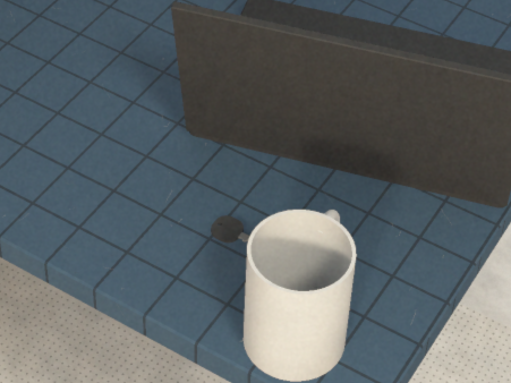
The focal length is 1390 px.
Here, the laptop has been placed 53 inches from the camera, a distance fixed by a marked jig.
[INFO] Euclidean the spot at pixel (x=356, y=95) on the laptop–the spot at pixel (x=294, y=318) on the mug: 10 inches
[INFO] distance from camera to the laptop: 53 inches
